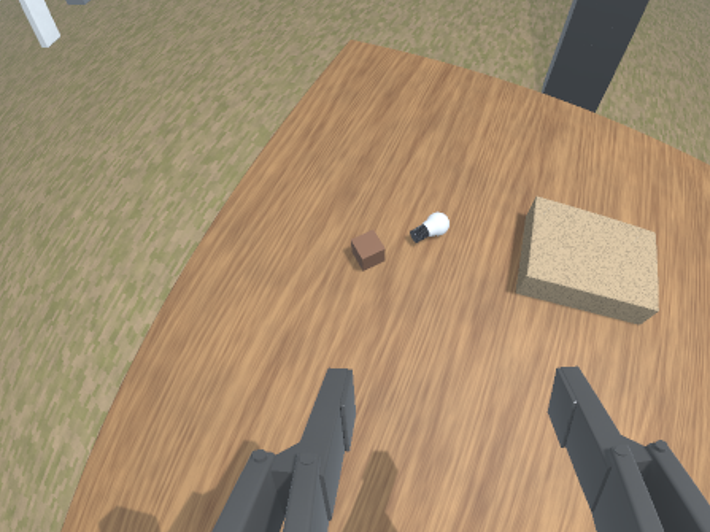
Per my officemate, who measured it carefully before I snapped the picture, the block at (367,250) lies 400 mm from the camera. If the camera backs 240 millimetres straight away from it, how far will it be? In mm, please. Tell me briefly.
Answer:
That would be 640 millimetres.
